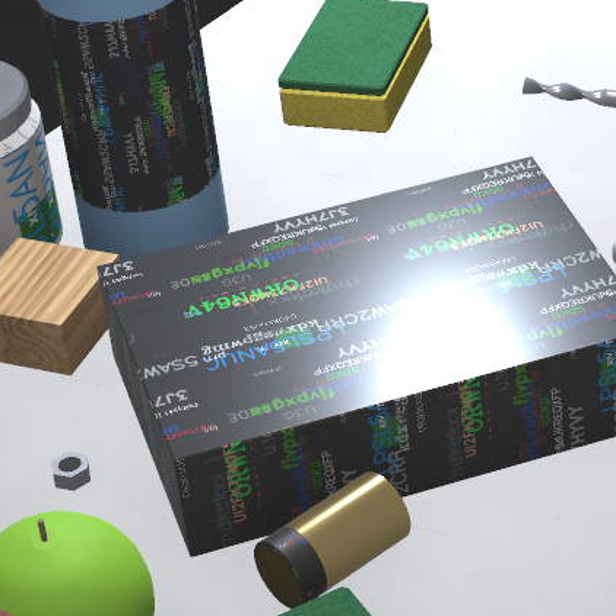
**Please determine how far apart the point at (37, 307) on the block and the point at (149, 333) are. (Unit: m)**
roughly 0.092 m

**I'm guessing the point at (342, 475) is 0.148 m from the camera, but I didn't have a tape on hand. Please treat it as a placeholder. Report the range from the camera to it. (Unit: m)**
roughly 1.093 m

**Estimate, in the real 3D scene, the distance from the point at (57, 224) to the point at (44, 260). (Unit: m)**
roughly 0.055 m

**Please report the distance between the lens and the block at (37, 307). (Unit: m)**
roughly 1.206 m

